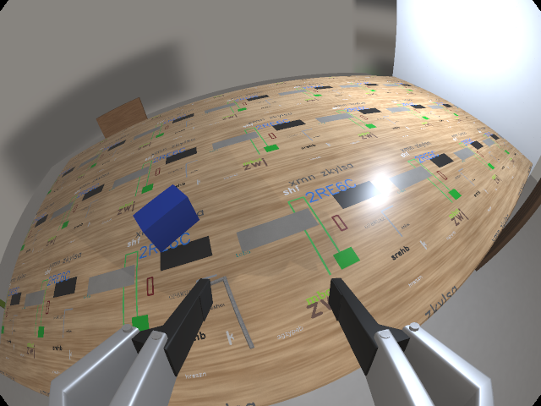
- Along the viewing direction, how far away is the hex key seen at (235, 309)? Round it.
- 15 cm
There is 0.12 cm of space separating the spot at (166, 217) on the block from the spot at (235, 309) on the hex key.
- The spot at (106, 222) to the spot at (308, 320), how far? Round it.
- 29 cm
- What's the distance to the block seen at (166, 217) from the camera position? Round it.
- 18 cm
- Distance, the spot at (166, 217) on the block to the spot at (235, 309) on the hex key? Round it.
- That 0.12 cm doesn't fit this picture. I'd estimate 11 cm.
